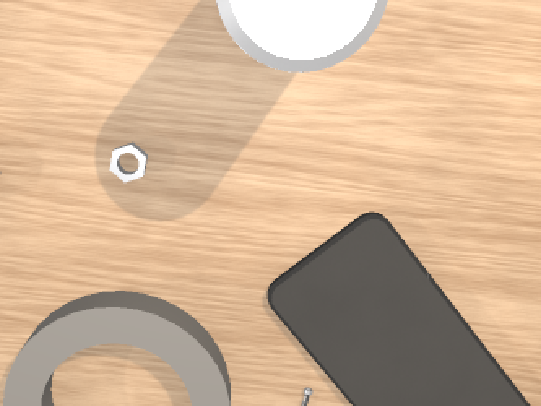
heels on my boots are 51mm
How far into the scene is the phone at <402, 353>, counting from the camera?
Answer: 411mm
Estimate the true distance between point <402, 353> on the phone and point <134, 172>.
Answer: 161mm
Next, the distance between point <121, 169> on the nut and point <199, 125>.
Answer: 43mm
